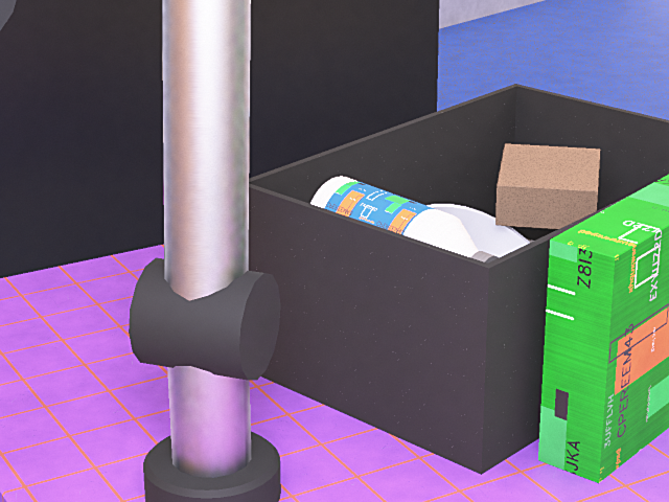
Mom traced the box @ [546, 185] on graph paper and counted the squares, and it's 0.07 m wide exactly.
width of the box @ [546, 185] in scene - 0.07 m
